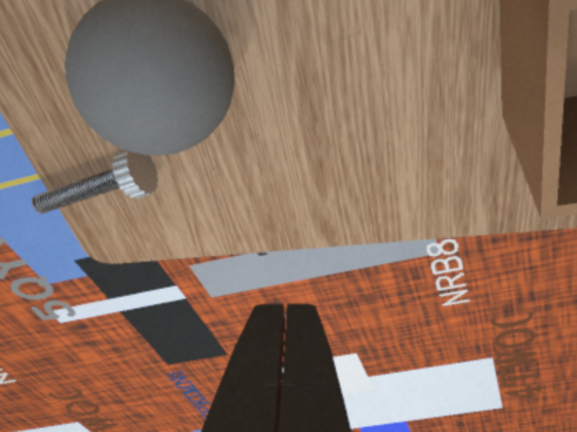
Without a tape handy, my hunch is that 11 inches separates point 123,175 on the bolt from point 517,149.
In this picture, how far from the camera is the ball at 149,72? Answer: 7.6 inches.
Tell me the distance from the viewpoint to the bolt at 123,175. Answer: 10.5 inches.
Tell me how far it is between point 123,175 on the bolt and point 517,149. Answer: 6.8 inches.
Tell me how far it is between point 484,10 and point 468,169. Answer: 3.2 inches.
